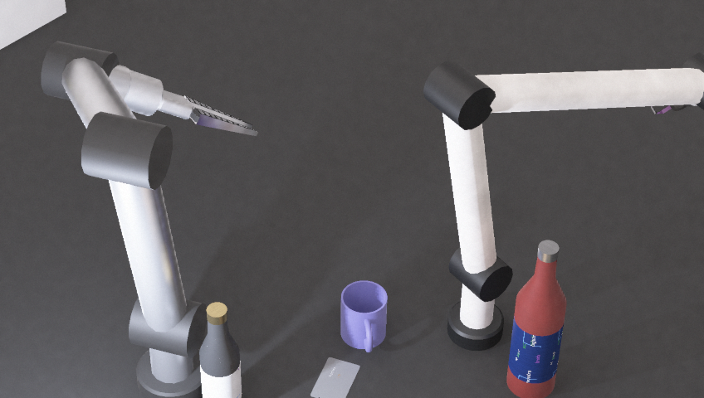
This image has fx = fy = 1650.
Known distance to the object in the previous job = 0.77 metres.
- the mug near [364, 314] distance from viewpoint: 2.6 metres
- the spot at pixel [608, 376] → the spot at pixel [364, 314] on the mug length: 0.4 metres
